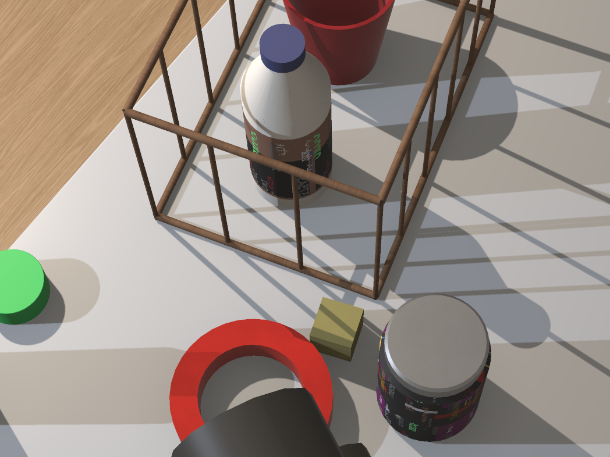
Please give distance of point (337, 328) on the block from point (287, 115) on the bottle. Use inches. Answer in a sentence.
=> The direct distance between point (337, 328) on the block and point (287, 115) on the bottle works out to 6.3 inches.
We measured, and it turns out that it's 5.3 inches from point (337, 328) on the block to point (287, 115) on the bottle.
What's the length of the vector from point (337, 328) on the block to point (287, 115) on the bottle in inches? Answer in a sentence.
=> Point (337, 328) on the block and point (287, 115) on the bottle are 5.3 inches apart.
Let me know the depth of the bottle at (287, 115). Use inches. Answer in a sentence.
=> The distance from the camera to the bottle at (287, 115) is 31.6 inches.
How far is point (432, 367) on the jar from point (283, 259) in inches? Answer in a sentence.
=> Going straight from point (432, 367) on the jar to point (283, 259) covers 6.3 inches.
